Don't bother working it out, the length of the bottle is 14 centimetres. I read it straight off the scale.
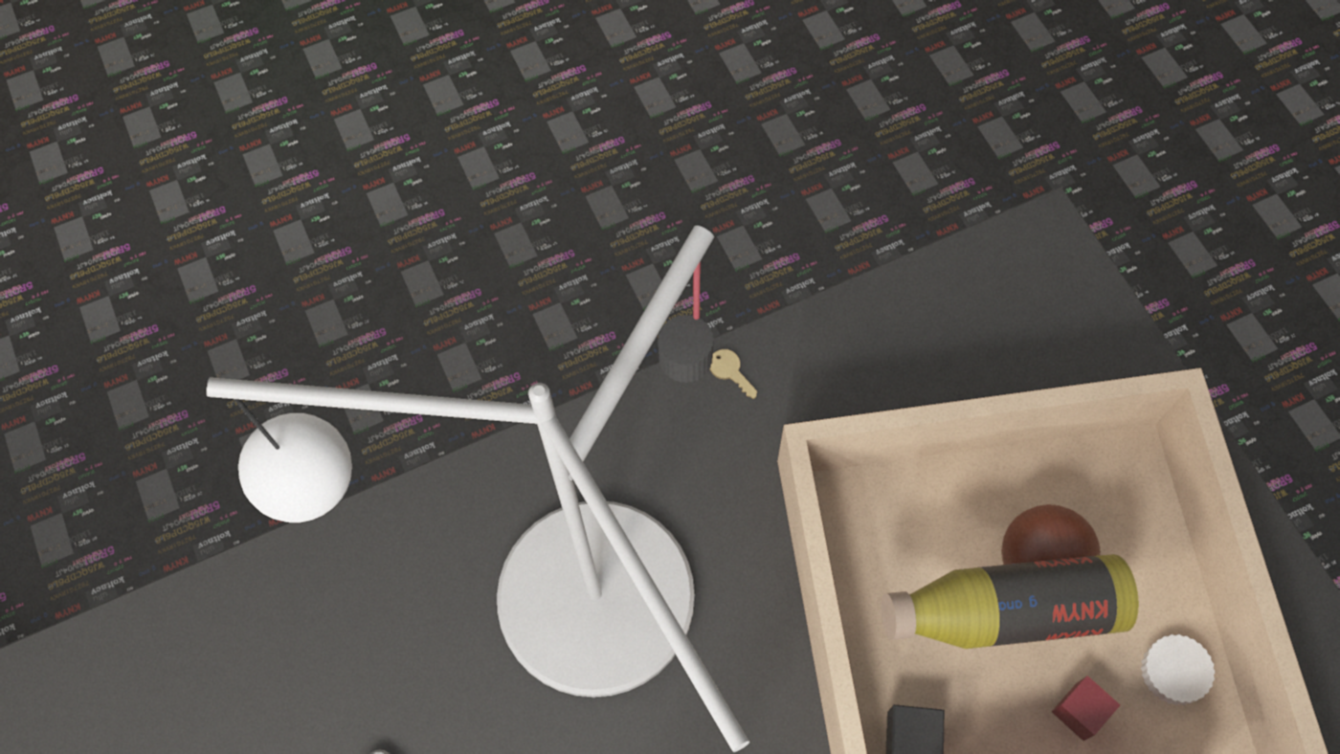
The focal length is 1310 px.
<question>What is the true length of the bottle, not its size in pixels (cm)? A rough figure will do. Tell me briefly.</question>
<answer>14 centimetres.</answer>
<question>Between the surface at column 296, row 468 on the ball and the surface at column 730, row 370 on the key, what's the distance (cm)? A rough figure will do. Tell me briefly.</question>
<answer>I get 36 centimetres.</answer>
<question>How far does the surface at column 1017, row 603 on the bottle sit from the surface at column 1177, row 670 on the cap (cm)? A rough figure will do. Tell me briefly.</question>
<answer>I get 14 centimetres.</answer>
